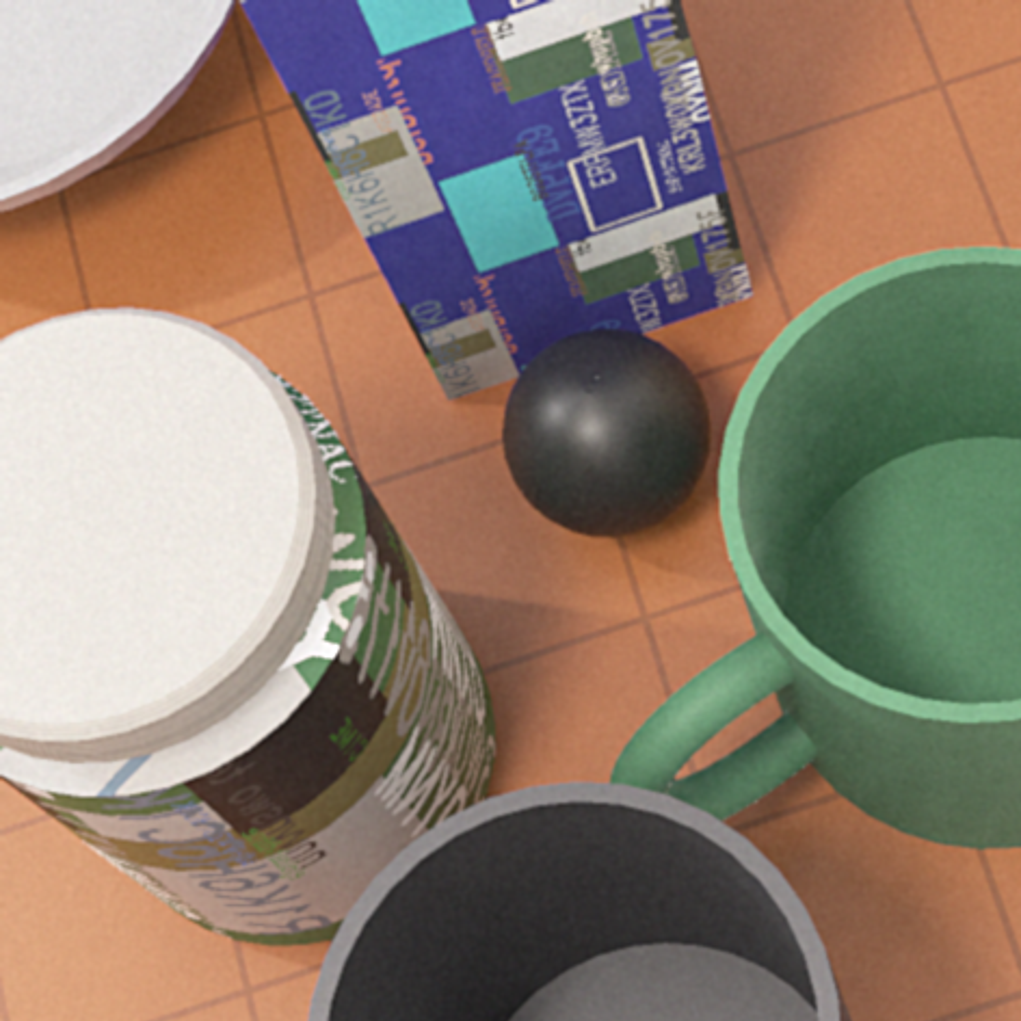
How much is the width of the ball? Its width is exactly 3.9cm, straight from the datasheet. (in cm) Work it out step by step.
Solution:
True span ≈ 3.9 cm (from the question)
No estimate is needed, so the answer is 3.9 cm.
